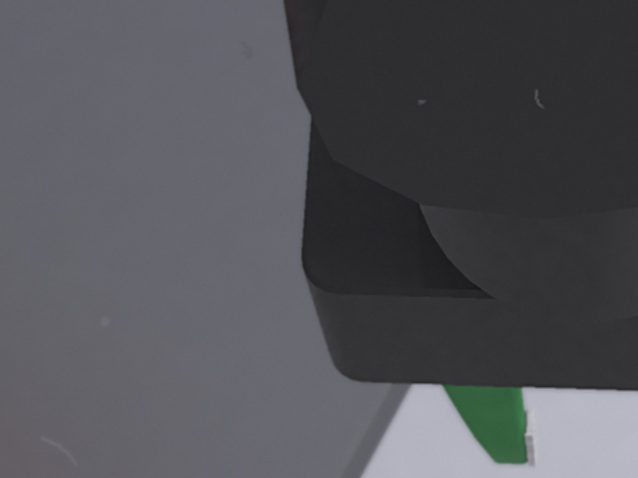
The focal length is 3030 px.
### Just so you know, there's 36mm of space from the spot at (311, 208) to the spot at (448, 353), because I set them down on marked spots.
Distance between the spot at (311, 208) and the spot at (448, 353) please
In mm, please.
36mm

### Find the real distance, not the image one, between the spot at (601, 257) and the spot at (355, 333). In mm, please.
62mm

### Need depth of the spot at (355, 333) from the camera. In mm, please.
457mm

